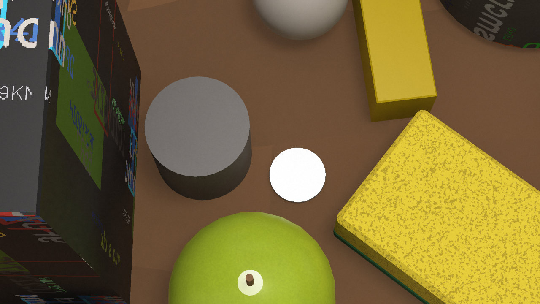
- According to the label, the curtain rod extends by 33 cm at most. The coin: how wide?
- In reality, the coin is 2.3 cm wide.
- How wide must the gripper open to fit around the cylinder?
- For the cylinder, the width is 3.8 cm.
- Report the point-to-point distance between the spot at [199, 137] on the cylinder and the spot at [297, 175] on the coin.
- Going straight from the spot at [199, 137] on the cylinder to the spot at [297, 175] on the coin covers 5.1 cm.
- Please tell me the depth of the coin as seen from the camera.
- The coin has a depth from the camera of 40.7 cm.
